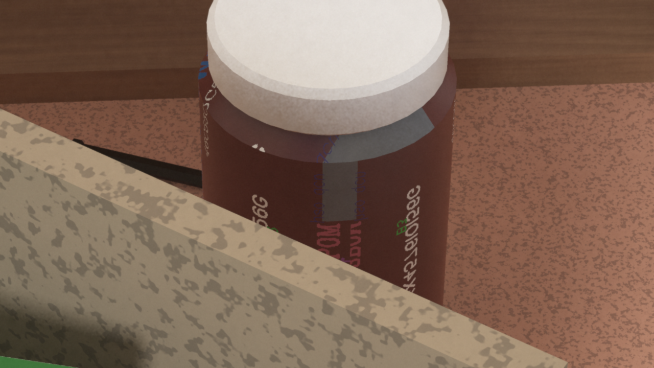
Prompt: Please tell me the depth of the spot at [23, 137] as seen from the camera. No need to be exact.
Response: 37 centimeters.

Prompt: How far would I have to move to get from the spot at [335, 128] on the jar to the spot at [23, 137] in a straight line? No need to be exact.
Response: Just about 19 centimeters.

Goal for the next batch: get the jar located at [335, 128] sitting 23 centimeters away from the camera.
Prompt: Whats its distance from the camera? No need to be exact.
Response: 55 centimeters, roughly.

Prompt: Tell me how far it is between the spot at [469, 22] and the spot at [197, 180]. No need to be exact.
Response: approx 11 centimeters

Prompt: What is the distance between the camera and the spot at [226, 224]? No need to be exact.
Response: Roughly 35 centimeters from the viewpoint.

